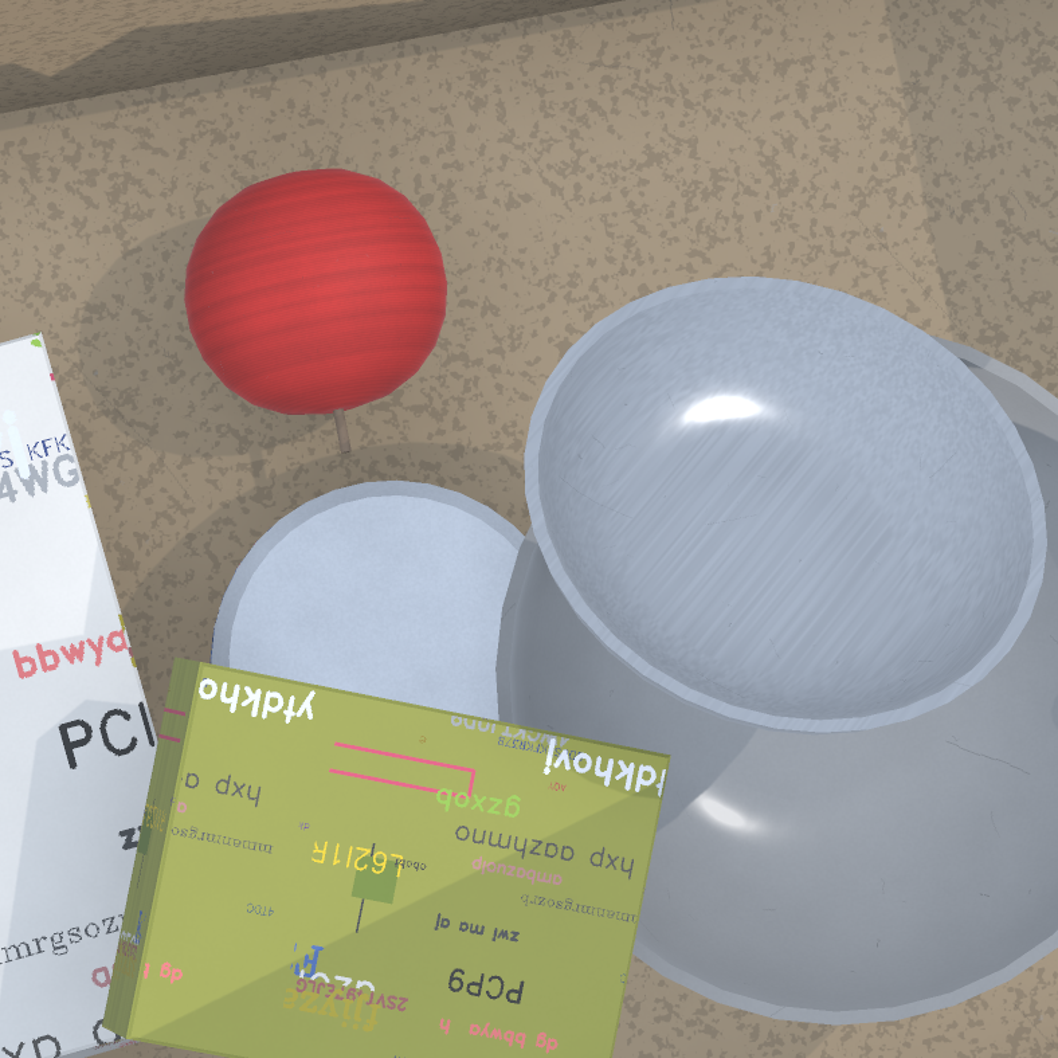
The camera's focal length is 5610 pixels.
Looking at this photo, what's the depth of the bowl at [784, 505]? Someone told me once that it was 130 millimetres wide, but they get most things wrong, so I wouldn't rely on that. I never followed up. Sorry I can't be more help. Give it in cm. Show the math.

Actual span ~ 11.4 cm
Opposite edges: (536, 407), (1032, 605)
Span in the image = sqrt((1032 - 536)**2 + (605 - 407)**2) = 534 px
Distance = focal length * actual span / span in the image = 5610 * 11.4 / 534 = 119.8 cm
